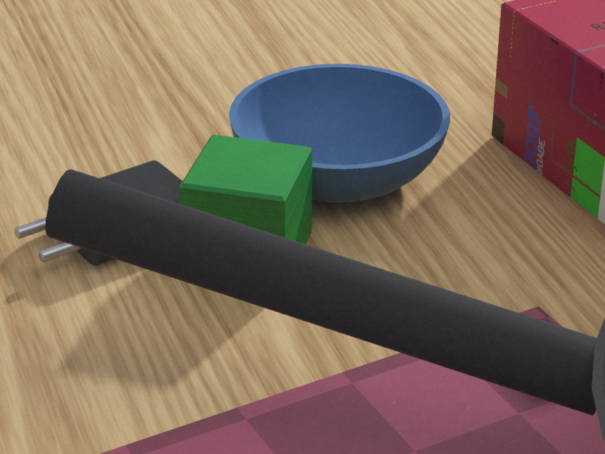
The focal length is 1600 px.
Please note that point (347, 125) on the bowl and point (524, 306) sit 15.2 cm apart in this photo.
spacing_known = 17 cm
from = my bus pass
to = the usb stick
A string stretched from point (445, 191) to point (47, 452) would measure 23.8 cm.
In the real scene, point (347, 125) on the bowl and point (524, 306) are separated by 15.2 cm, point to point.
